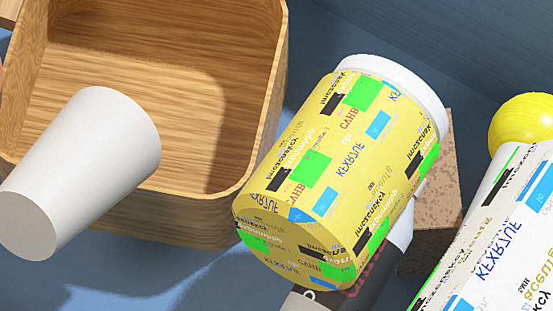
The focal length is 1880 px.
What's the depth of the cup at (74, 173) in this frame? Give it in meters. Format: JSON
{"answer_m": 1.118}

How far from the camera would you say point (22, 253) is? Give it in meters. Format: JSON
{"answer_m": 1.125}

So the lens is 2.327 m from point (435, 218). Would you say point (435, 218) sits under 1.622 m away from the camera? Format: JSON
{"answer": false}

